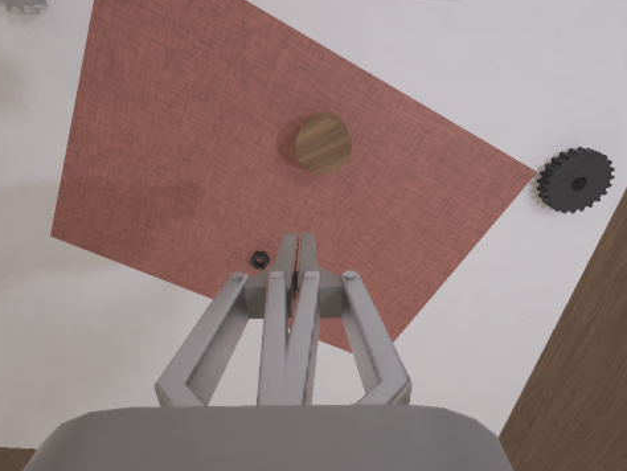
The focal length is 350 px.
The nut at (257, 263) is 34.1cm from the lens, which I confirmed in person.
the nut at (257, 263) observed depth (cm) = 34.1
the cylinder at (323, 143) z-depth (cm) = 26
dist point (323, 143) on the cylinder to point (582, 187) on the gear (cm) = 22.2
